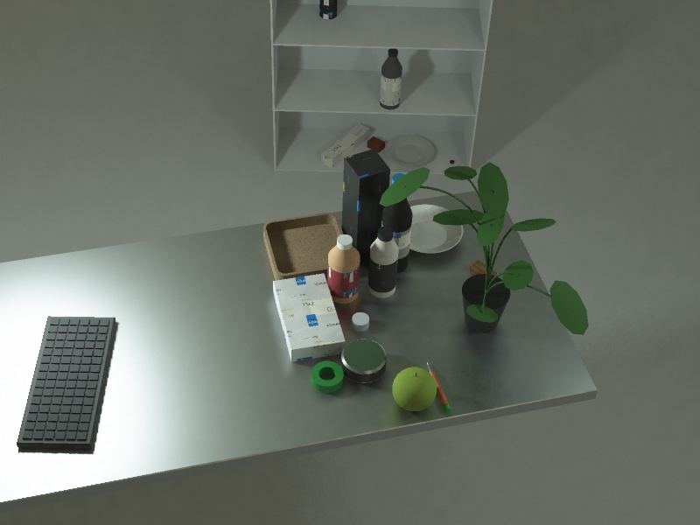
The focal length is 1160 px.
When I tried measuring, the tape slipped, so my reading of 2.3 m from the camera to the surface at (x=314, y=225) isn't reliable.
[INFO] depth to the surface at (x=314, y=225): 2.46 m
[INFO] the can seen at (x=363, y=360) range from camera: 2.16 m
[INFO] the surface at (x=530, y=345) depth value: 2.25 m
